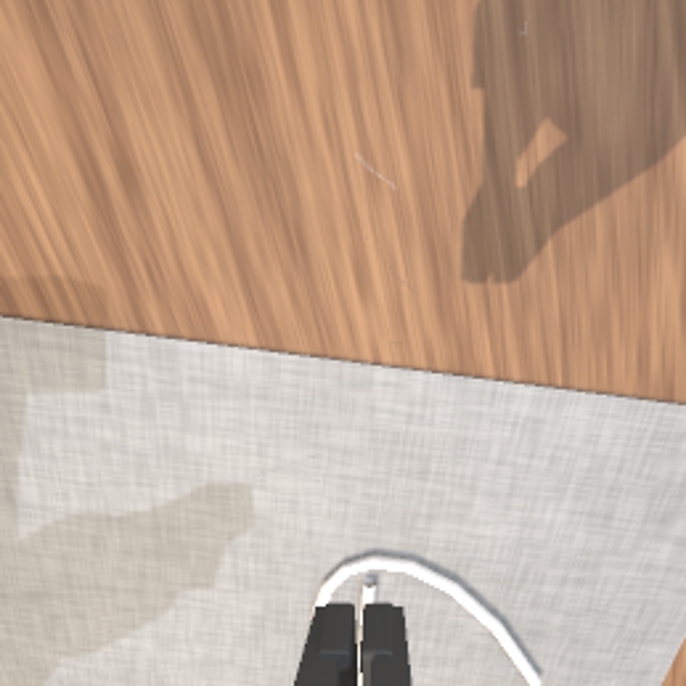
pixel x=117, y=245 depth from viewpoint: 22.4 cm
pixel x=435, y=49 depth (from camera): 19.1 cm
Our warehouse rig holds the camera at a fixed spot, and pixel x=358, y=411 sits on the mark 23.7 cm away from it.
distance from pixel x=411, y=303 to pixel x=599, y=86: 9.9 cm
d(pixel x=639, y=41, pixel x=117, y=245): 20.2 cm
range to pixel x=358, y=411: 23.7 cm
